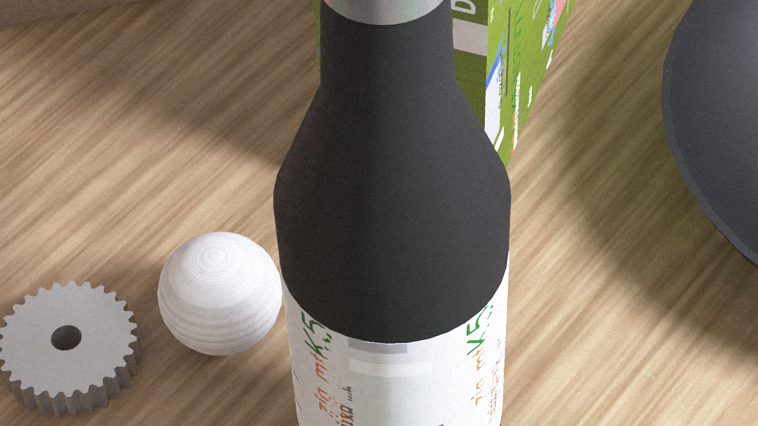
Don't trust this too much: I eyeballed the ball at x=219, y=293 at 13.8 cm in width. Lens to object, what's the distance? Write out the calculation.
Actual size: about 3.9 cm
Edge pixels: (169, 257), (269, 329)
Size in pixels = sqrt((269 - 169)^2 + (329 - 257)^2) = 123 px
Focal length: about 1840 px
Distance from the camera = focal length * actual size / size in pixels = 1840 * 3.9 / 123 = 58.3 cm
